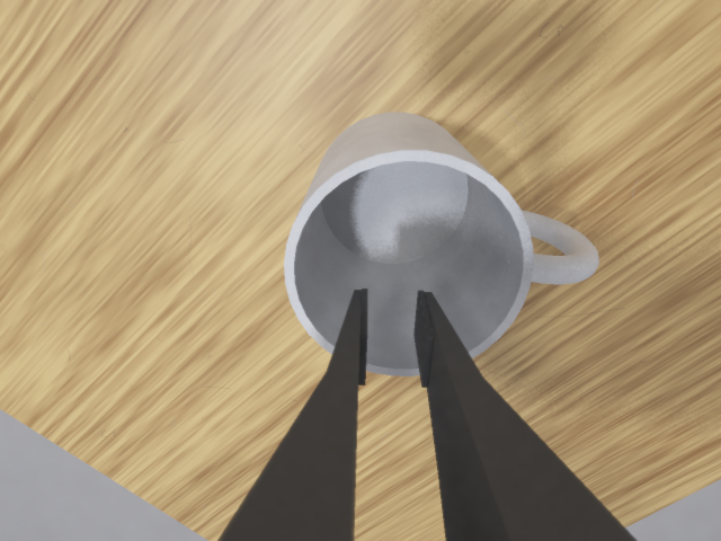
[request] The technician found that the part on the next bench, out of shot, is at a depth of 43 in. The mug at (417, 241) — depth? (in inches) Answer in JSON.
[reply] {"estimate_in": 9.2}
